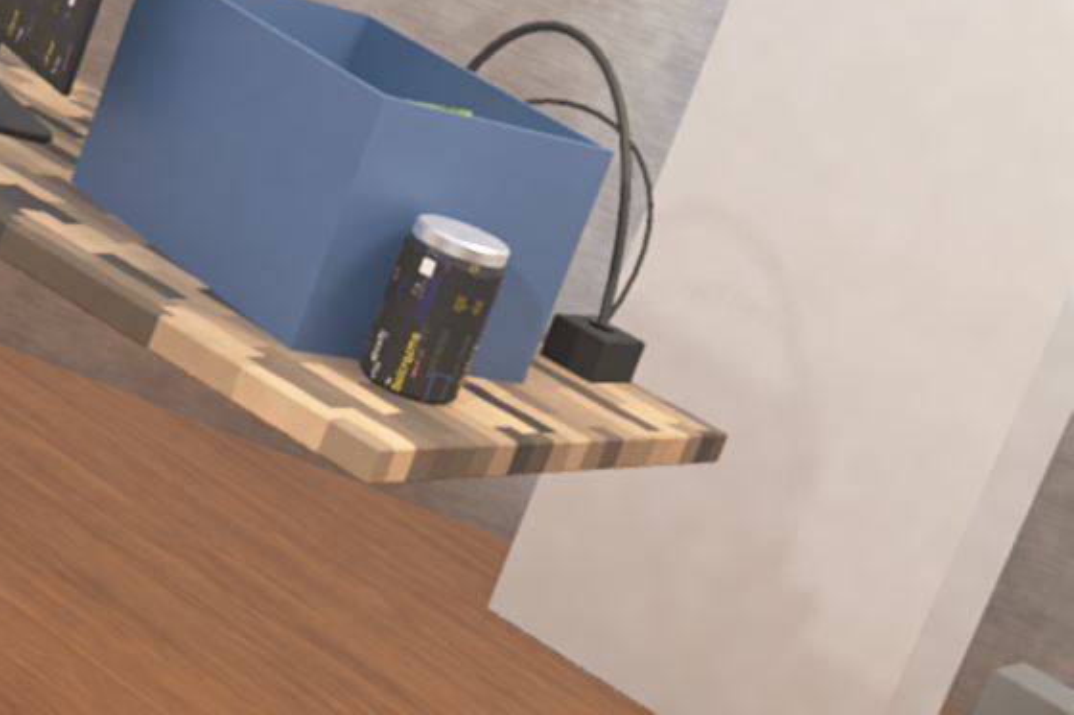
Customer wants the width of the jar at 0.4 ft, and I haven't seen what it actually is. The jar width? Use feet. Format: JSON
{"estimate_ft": 0.3}
